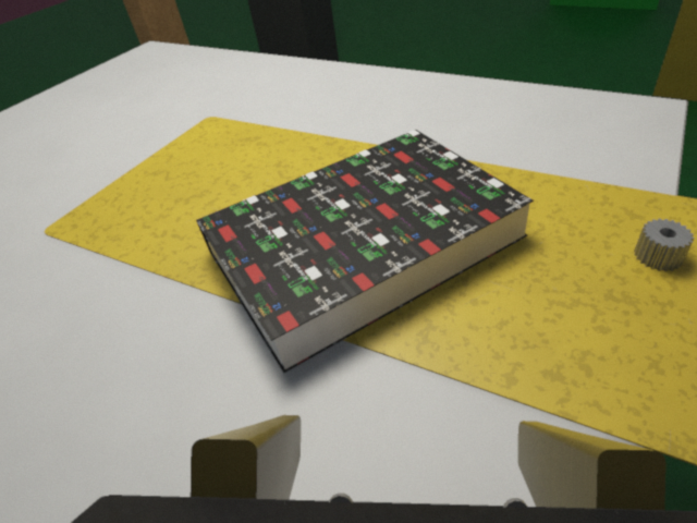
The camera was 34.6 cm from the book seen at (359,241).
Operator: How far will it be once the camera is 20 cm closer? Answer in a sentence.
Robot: That comes to 14.6 cm.
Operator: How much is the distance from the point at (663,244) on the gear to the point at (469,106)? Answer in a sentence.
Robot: I get 29.9 cm.
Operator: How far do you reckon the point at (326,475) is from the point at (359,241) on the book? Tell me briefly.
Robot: 15.7 cm
